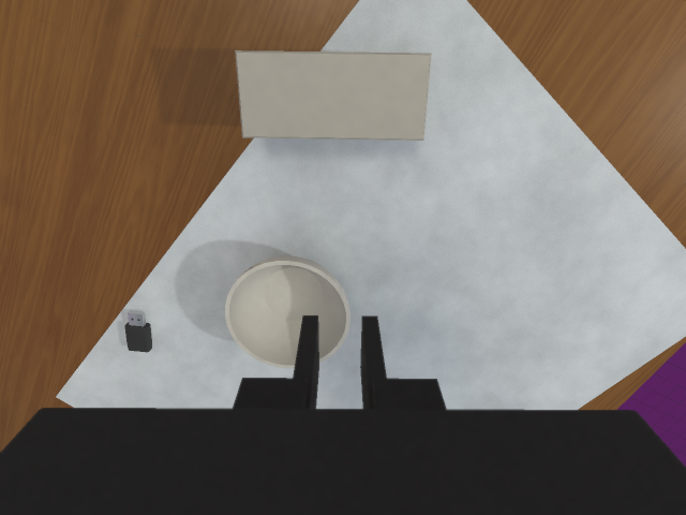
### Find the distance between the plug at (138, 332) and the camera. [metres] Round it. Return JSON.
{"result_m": 0.34}

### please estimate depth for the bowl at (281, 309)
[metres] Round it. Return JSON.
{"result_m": 0.33}

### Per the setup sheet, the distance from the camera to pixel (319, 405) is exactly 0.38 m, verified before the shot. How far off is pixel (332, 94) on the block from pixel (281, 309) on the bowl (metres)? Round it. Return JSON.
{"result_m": 0.18}

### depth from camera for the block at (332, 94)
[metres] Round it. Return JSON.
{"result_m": 0.23}

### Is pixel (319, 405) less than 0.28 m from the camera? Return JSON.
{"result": false}

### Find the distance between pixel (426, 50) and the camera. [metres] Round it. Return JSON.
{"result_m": 0.26}

